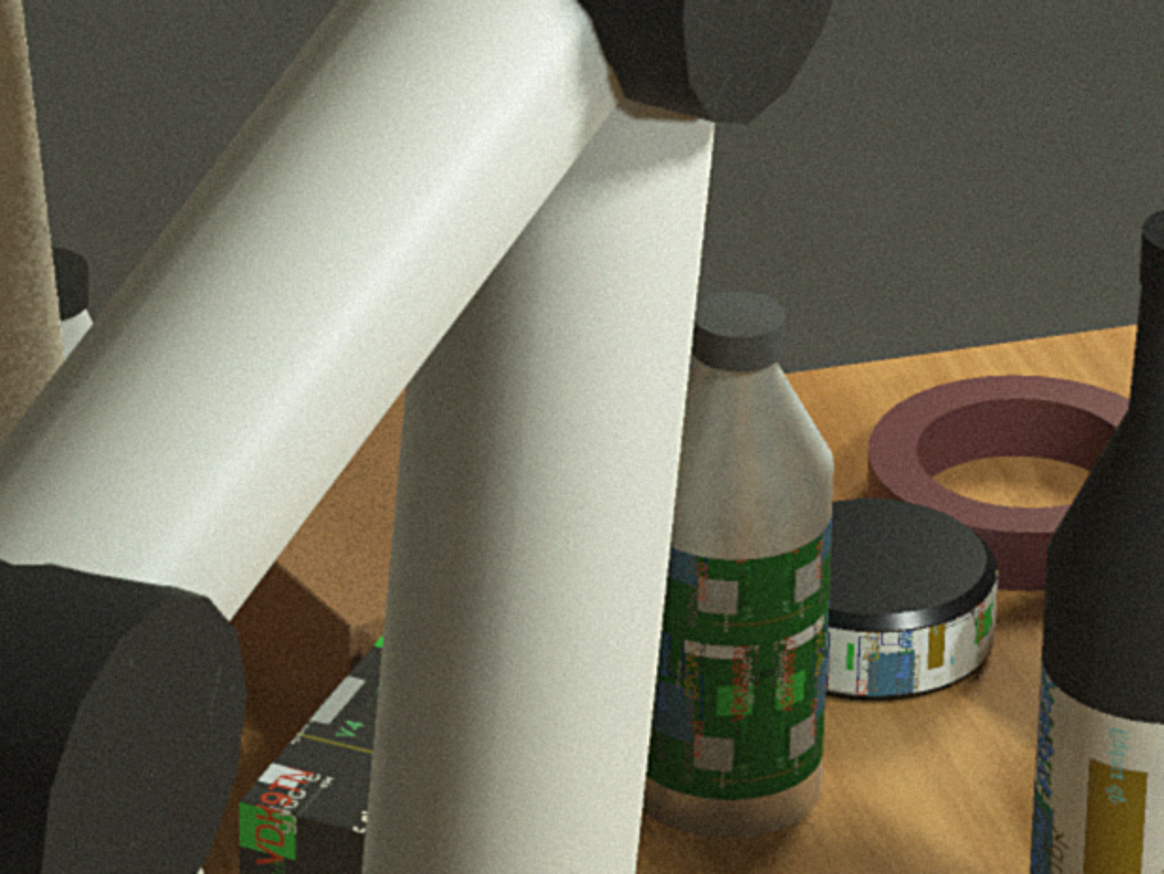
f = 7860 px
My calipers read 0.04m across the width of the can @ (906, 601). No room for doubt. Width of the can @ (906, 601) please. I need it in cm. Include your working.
Physical size ≈ 4.0 cm (your figure)
No estimate is needed, so the answer is 4.0 cm.
